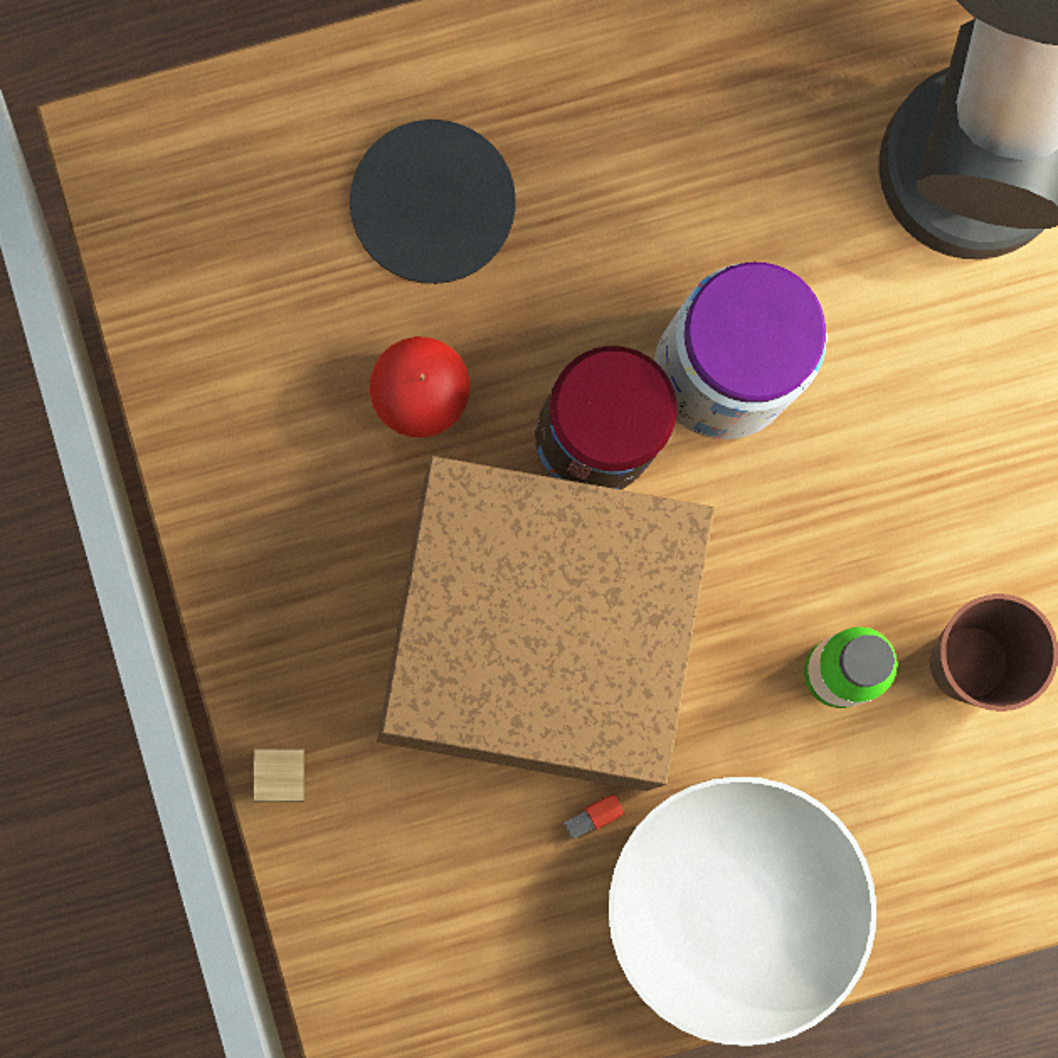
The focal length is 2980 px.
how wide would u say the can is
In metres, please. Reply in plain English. I'd put it at 0.07 m.
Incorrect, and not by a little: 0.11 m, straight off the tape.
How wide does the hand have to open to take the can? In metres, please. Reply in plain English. 0.11 m wide.
